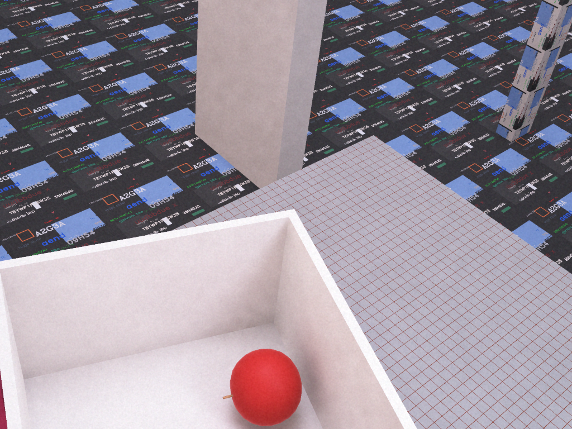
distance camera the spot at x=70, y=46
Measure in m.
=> 2.982 meters.
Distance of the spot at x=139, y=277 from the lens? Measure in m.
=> 0.749 meters.
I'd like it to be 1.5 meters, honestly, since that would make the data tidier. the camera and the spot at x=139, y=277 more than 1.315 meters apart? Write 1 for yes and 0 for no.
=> 0
